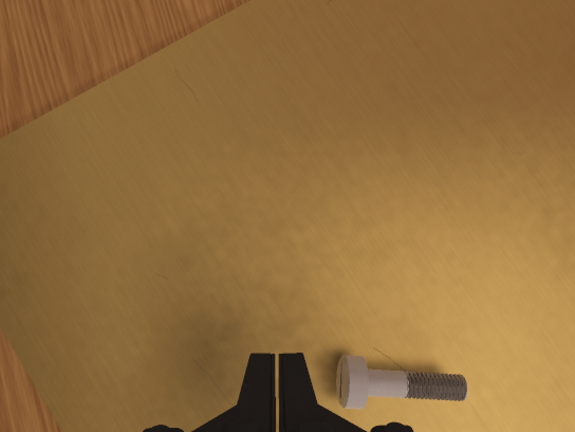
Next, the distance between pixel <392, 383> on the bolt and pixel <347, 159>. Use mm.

110 millimetres

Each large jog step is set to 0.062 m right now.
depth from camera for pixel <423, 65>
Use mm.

253 millimetres

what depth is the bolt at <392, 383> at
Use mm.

205 millimetres

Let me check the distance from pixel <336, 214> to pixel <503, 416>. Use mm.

126 millimetres

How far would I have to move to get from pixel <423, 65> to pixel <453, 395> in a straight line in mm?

167 millimetres

